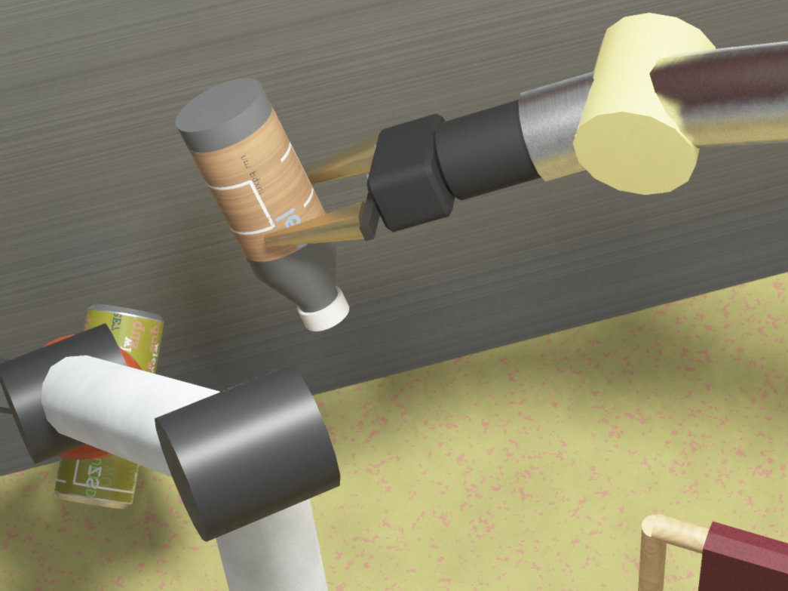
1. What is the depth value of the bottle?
1.39 metres.
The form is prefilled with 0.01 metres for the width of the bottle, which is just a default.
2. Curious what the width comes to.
0.06 metres.
